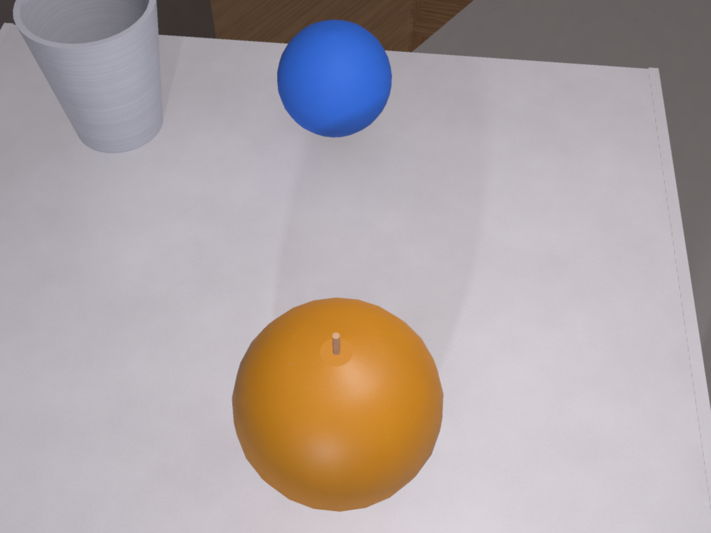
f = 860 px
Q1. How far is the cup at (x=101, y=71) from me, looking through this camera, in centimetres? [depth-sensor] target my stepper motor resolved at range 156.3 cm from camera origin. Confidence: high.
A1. I'd say 39.1 cm.

